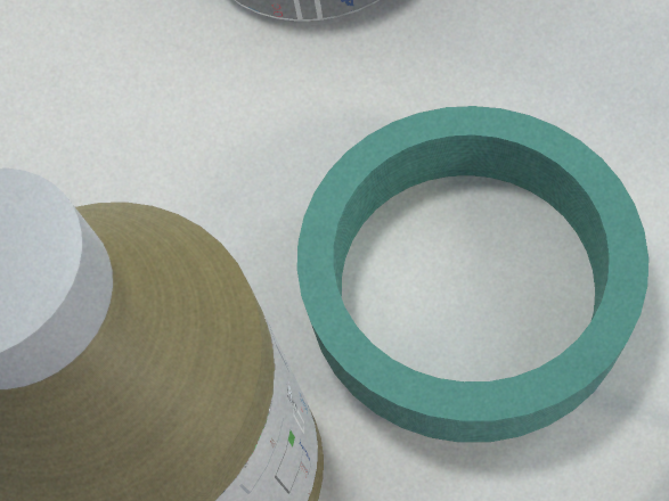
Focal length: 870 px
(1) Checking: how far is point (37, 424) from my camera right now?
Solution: roughly 5.3in
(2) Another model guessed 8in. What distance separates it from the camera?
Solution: roughly 5.3in
